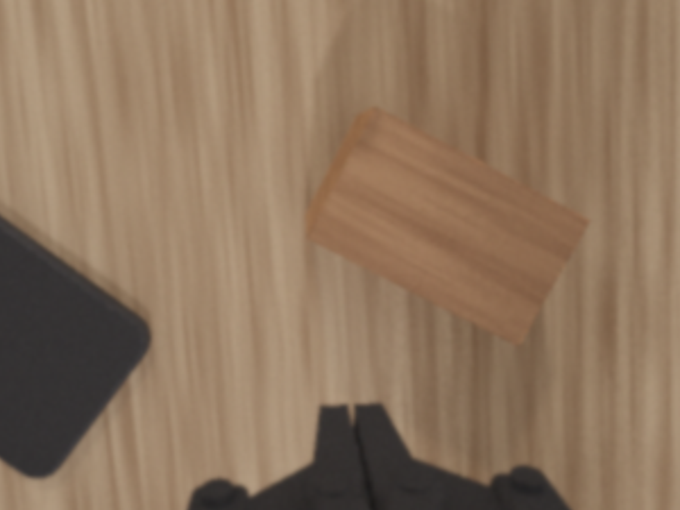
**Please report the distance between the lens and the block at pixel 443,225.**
0.17 m

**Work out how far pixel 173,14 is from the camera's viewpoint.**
0.21 m

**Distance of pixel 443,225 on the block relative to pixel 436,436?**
0.11 m

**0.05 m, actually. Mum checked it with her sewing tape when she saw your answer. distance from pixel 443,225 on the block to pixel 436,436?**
0.05 m

